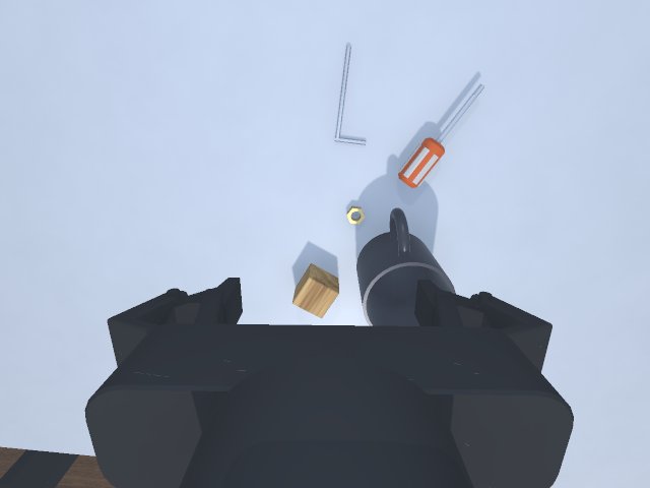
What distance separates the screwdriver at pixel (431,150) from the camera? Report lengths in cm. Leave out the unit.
30.4
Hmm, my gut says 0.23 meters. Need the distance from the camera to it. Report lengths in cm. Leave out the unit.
30.4
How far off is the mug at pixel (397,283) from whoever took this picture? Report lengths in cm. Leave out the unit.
37.4
